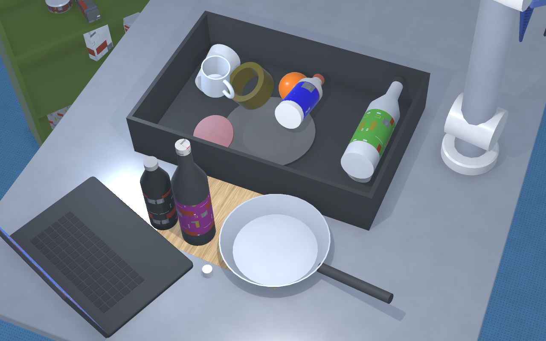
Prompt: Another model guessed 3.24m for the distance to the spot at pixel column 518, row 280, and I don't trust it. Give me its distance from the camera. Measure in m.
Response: 2.77m

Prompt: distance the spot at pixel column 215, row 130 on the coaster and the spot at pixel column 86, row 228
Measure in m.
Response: 0.38m

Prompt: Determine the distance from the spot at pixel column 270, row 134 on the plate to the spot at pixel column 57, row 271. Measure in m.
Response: 0.6m

